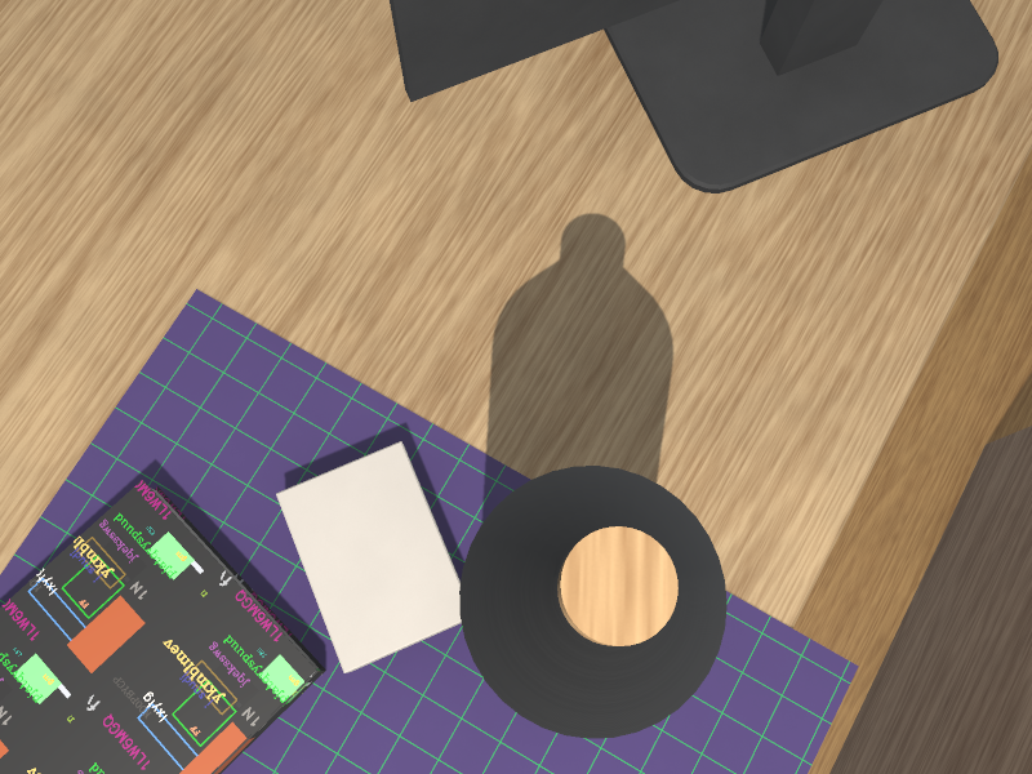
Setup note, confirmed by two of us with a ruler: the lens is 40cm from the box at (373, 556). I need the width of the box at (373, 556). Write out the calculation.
Depth ≈ 40.0 cm, as given
Endpoints: (310, 583), (438, 530)
Apparent size = √((438 − 310)² + (583 − 530)²) = 139 px
Focal length ≈ 1030 px
Real size = depth × apparent size ÷ focal length = 40.0 × 139 ÷ 1030 = 5.4 cm
